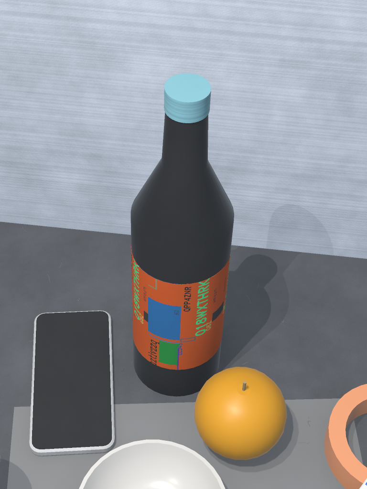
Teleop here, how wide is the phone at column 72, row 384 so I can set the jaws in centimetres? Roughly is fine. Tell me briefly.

Something like 7 centimetres.

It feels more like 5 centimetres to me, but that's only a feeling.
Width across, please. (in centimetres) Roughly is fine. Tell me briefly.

It's about 7 centimetres across.

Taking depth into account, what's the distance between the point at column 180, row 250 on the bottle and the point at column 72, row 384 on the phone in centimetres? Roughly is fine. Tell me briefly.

My estimate is 20 centimetres.

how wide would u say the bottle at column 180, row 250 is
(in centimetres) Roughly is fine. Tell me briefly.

I'd put it at 7 centimetres.

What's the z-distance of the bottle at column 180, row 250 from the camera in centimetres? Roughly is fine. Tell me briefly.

About 64 centimetres from the camera.

